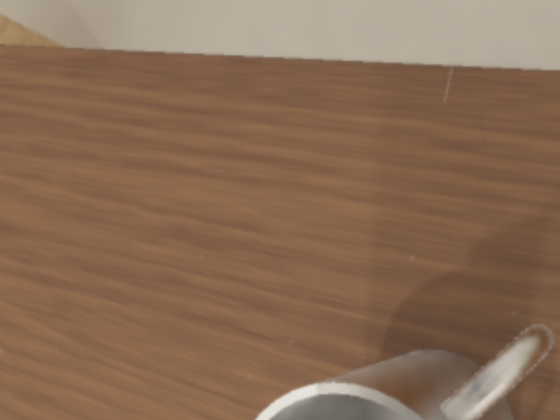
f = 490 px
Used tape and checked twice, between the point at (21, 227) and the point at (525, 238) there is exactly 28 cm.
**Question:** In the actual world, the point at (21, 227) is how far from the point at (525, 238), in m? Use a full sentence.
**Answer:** The point at (21, 227) and the point at (525, 238) are 0.28m apart.

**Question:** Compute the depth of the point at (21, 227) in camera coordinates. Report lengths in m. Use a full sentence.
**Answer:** The distance between the lens and the point at (21, 227) is 0.321m.

